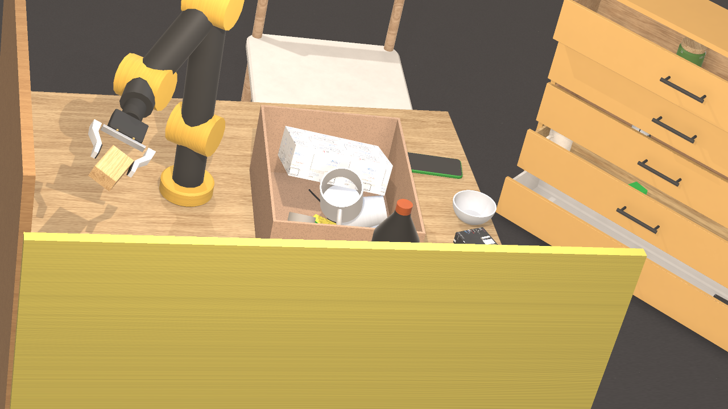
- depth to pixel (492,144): 5.23 m.
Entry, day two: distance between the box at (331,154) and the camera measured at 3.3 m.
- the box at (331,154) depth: 3.3 m.
